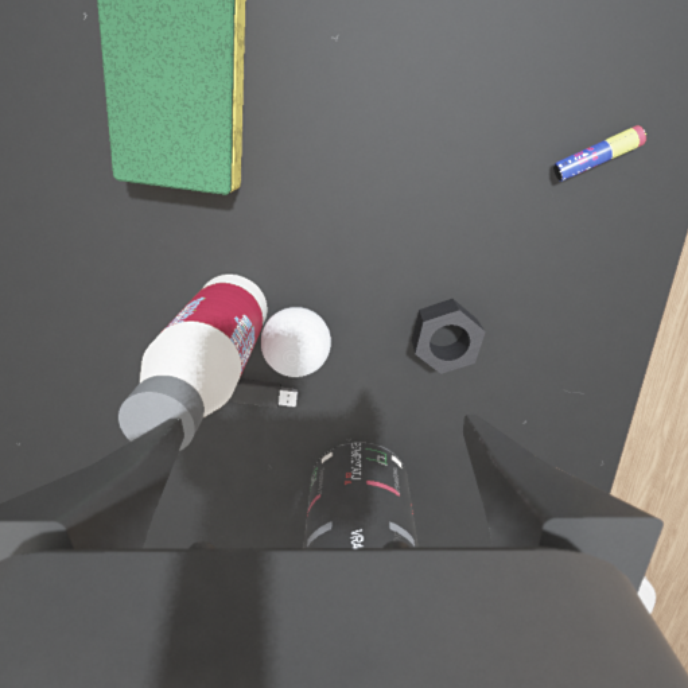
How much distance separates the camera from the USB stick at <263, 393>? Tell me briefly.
Roughly 30.7 cm.

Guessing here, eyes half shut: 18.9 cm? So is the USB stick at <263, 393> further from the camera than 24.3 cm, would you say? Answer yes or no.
yes

